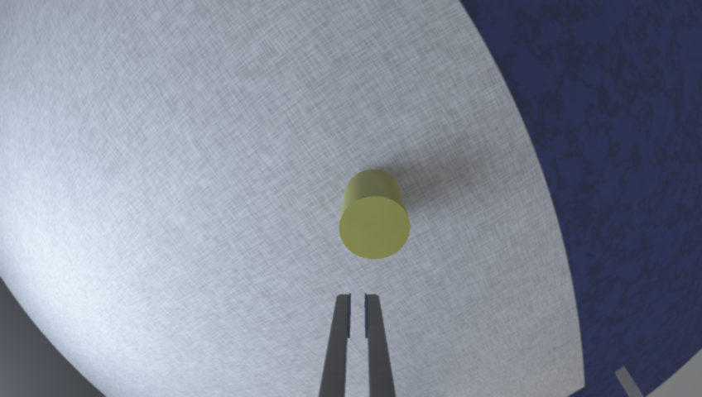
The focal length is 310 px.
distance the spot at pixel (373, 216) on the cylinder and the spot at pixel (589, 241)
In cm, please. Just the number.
152.1
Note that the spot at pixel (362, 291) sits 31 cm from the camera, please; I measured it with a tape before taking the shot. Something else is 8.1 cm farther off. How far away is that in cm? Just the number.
39.1
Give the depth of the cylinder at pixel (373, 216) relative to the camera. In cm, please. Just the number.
20.9
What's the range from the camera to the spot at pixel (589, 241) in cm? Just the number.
117.2
